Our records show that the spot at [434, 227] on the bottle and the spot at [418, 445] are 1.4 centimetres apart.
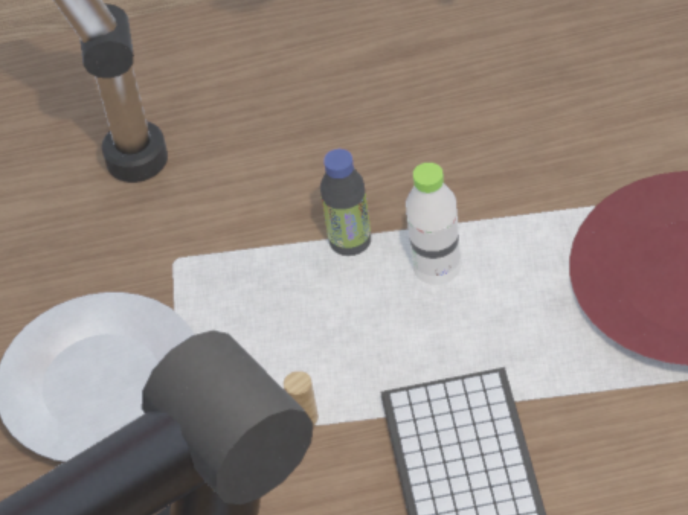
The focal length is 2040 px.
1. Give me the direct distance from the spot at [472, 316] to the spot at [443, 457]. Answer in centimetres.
19 centimetres
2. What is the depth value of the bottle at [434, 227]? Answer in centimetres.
210 centimetres
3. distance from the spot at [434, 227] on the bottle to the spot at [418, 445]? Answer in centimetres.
Roughly 23 centimetres. The 1.4 centimetres figure must have the wrong number or unit.
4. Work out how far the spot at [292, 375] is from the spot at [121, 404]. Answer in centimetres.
20 centimetres
